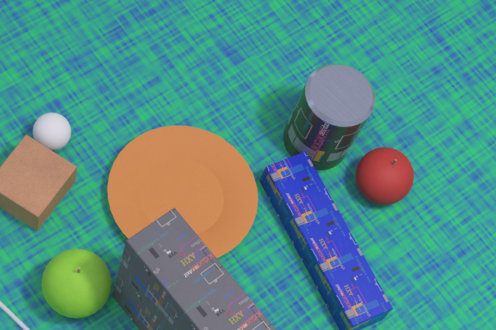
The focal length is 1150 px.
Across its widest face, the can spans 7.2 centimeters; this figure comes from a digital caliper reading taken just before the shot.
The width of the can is 7.2 centimeters.
